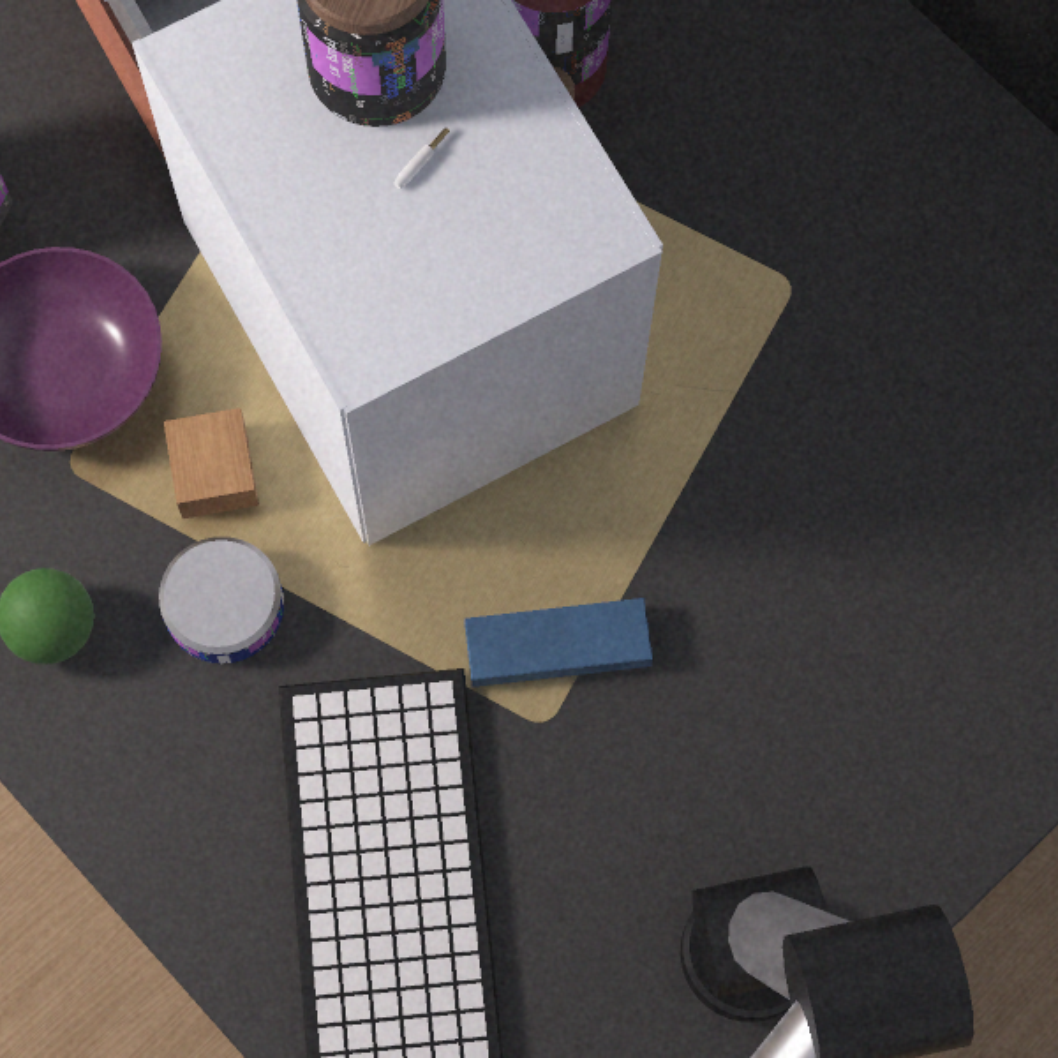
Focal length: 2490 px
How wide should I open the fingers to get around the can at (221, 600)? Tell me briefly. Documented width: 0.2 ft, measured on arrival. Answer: It's 0.2 ft.
